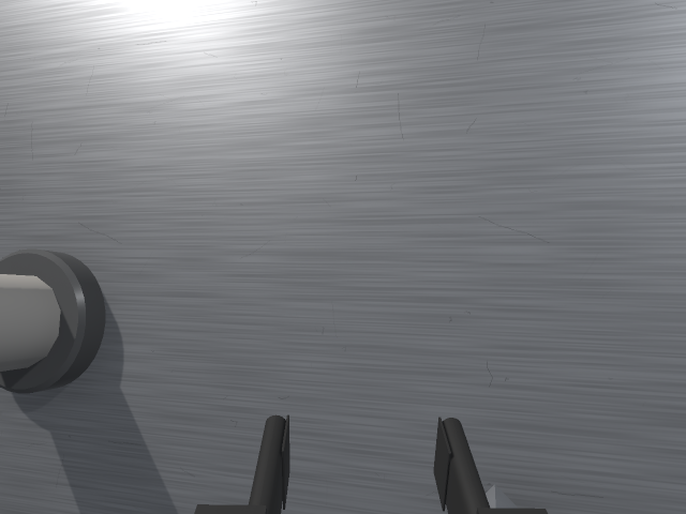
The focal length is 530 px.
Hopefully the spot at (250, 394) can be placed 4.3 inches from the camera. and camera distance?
12 inches

